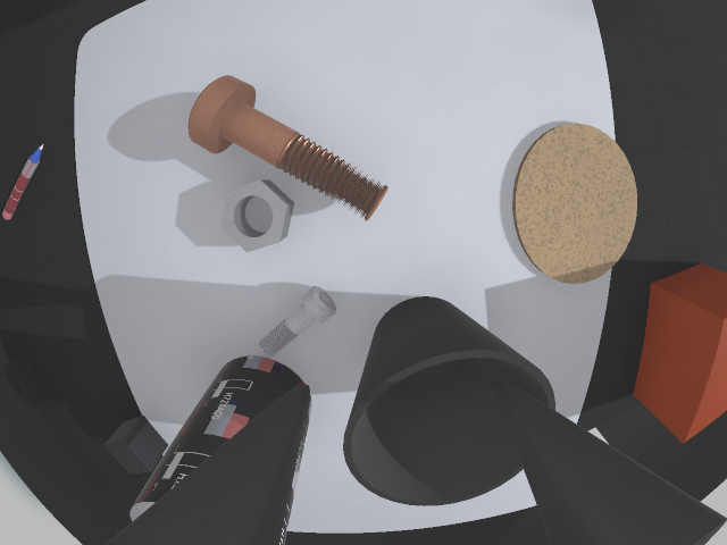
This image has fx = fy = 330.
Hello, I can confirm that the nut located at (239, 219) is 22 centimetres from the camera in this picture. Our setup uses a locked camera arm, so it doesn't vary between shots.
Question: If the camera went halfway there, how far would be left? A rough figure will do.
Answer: 11 centimetres

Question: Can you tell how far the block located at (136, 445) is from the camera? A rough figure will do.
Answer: 26 centimetres

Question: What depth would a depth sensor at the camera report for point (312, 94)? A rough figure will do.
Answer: 21 centimetres

